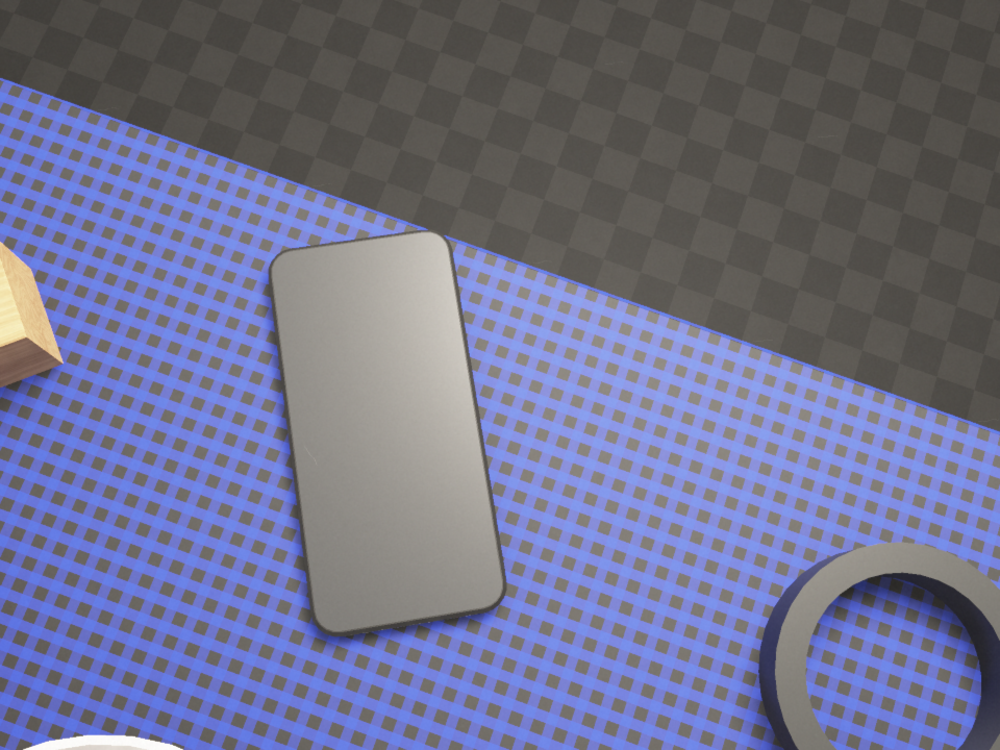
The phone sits 461 millimeters from the camera.
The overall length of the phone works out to 156 millimeters.
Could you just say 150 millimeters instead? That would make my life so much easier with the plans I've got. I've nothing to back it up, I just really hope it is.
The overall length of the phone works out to 156 millimeters.
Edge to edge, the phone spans 75 millimeters.
